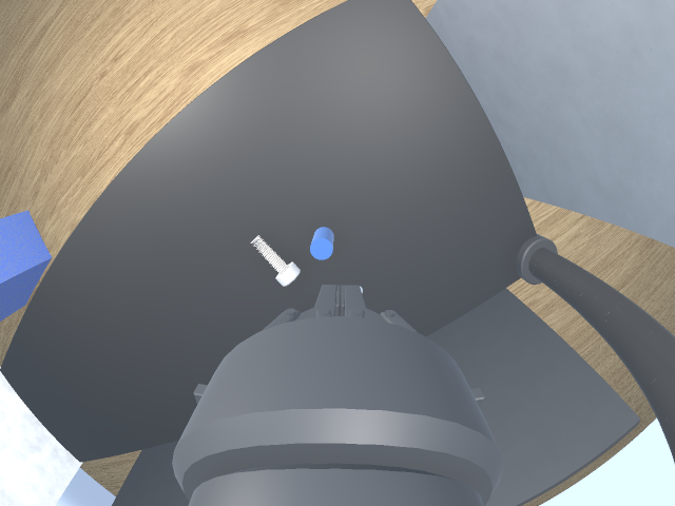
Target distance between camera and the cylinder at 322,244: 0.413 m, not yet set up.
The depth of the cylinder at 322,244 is 0.406 m.
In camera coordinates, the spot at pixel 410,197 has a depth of 0.454 m.
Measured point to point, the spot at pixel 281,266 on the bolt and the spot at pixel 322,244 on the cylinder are 0.093 m apart.
